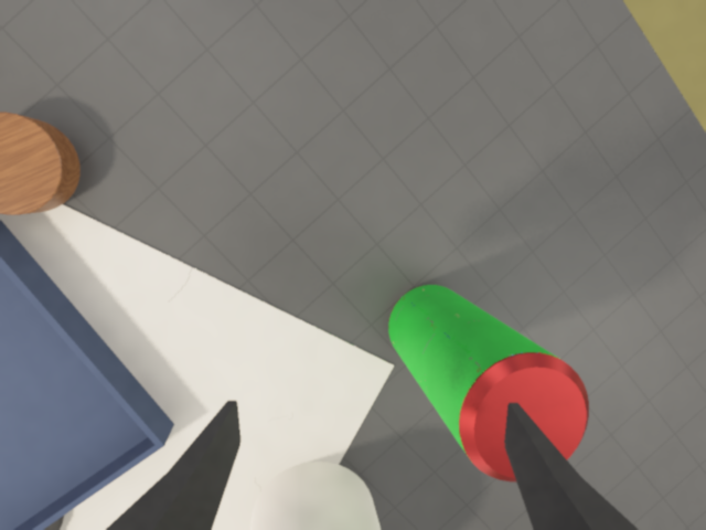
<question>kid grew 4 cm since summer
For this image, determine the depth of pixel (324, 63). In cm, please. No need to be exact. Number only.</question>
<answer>28</answer>
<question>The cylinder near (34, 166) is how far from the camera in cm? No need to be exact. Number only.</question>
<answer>24</answer>
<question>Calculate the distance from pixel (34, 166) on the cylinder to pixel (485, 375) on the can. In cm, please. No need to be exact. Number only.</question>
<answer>24</answer>
